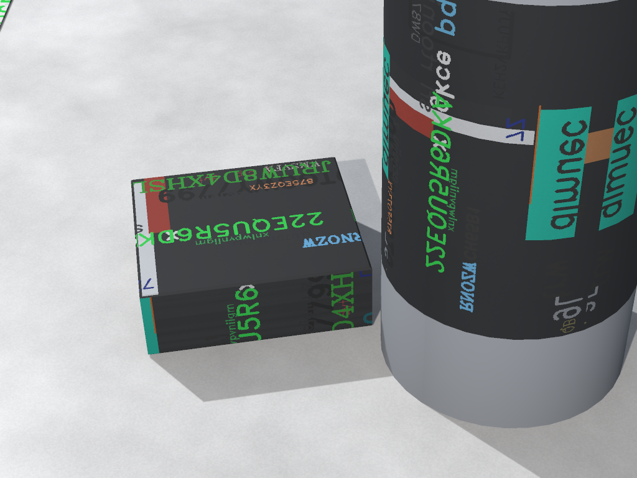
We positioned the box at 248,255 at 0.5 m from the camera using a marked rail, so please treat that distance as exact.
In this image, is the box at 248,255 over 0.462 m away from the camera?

yes

